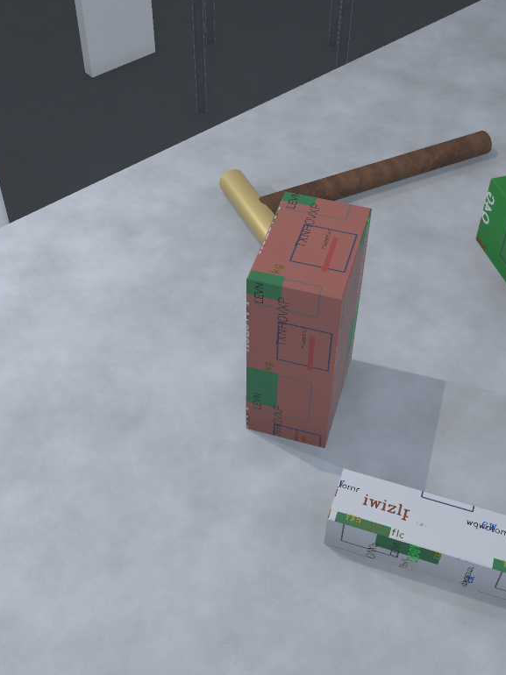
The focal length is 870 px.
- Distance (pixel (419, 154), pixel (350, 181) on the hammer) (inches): 3
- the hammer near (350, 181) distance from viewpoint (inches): 34
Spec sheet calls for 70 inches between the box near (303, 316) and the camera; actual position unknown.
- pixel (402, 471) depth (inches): 26
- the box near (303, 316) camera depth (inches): 23
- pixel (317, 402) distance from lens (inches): 25
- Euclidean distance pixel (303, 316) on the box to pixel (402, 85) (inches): 22
